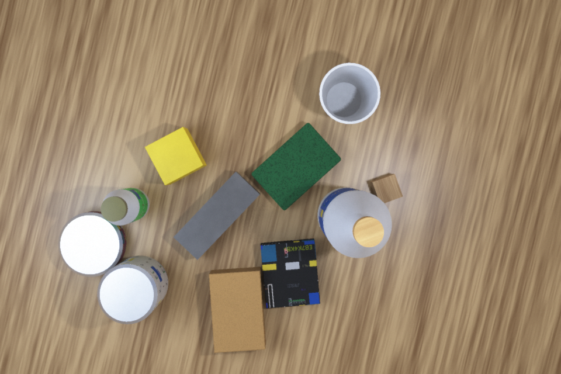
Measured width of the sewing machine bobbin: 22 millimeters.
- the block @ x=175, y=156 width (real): 59 millimeters
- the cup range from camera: 1143 millimeters
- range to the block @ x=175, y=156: 1094 millimeters
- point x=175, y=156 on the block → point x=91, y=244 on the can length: 163 millimeters
